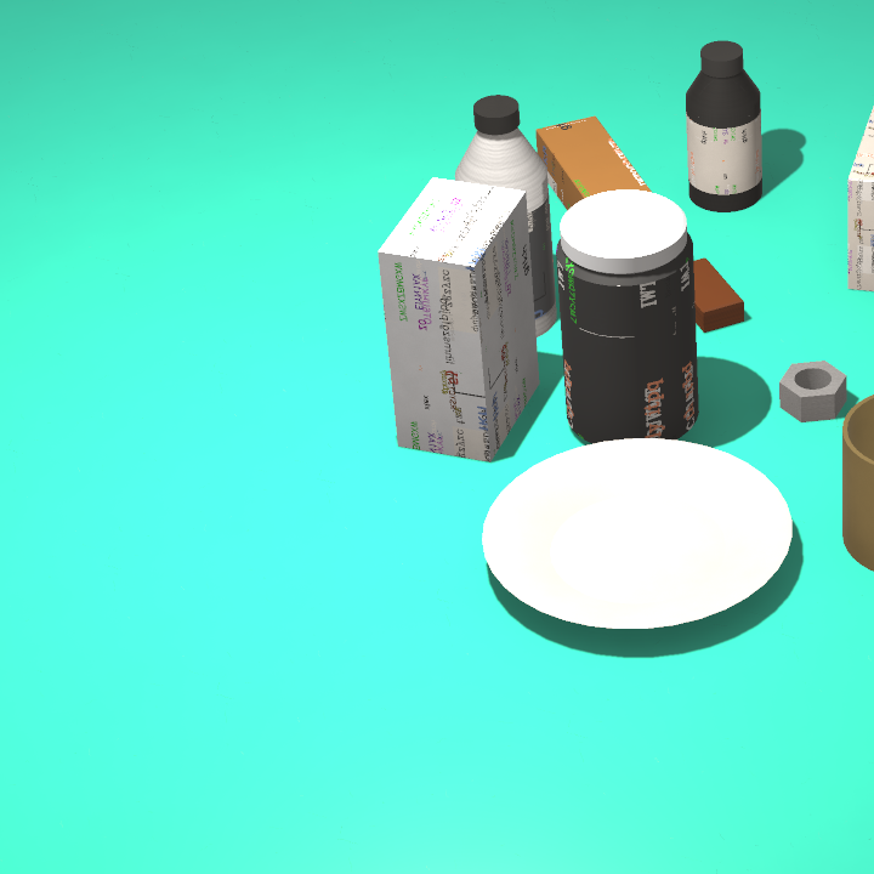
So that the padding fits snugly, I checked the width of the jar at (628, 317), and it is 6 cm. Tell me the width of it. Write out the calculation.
Real span = 6.0 cm (from the question)
No estimate is needed, so the answer is 6.0 cm.
